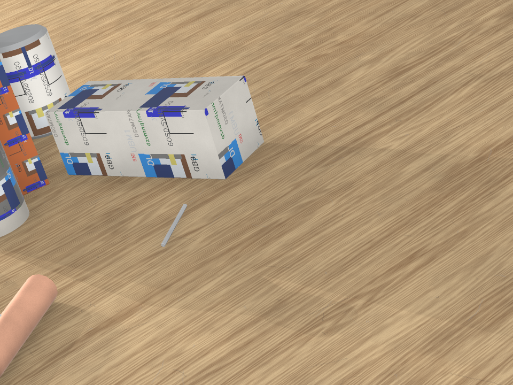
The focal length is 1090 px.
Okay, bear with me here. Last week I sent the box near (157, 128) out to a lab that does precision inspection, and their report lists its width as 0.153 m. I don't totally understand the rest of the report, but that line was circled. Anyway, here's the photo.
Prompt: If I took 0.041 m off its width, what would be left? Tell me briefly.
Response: Going by the figure you gave, it's 0.112 m.

